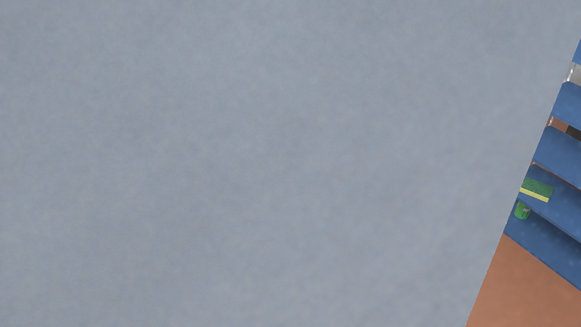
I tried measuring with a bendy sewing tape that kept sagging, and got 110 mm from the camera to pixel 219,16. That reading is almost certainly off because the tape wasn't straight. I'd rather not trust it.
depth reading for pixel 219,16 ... 107 mm
